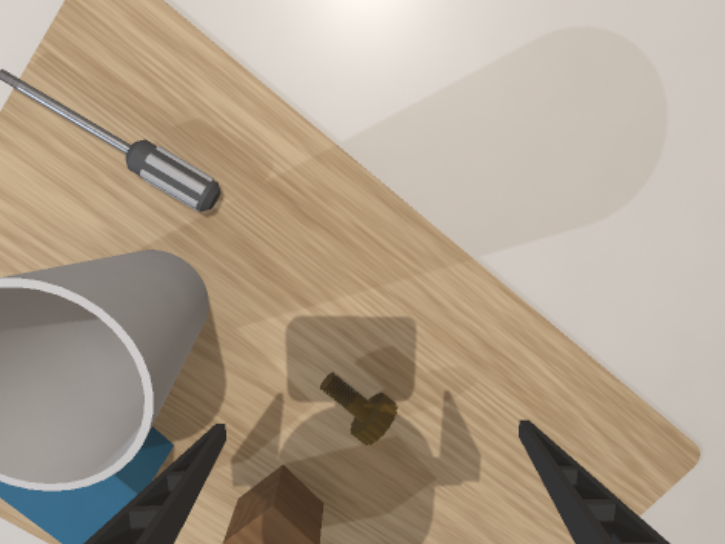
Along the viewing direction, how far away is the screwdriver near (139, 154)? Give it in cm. 24 cm
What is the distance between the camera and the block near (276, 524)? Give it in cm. 26.5 cm
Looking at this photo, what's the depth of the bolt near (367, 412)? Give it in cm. 26.9 cm
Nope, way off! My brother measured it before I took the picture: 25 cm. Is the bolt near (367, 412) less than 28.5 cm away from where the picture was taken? yes
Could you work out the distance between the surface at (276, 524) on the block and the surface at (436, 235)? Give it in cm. 16.6 cm
